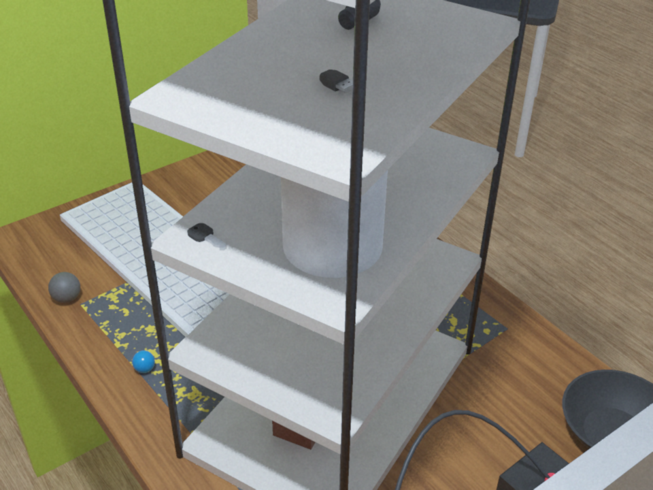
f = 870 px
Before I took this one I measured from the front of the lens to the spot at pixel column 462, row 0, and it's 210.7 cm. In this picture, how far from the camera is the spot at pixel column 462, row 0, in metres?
2.107 m
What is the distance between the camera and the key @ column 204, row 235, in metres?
0.652 m
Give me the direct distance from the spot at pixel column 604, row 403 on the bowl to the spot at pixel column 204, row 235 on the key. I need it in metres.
0.449 m
